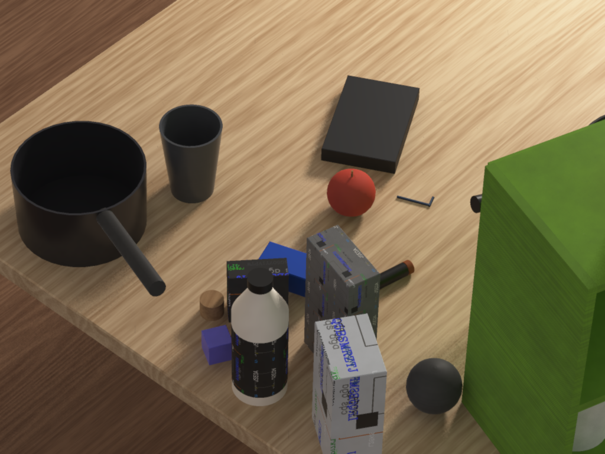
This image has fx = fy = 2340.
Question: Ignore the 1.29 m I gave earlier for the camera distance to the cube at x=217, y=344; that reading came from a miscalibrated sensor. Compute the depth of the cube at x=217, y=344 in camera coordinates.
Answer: Maybe 2.81 m.

